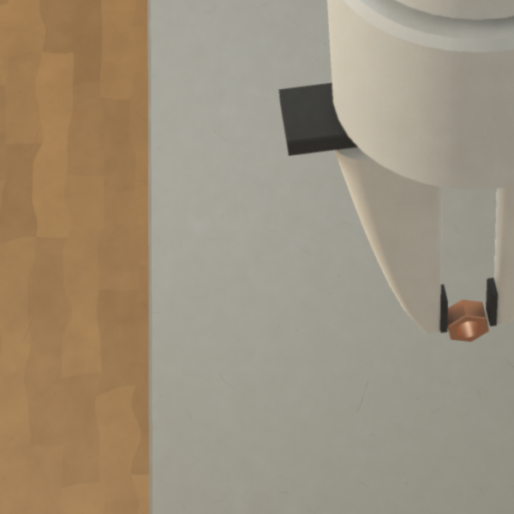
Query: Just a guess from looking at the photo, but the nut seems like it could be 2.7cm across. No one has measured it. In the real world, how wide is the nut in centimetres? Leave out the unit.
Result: 1.2
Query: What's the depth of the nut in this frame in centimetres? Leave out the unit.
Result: 56.2
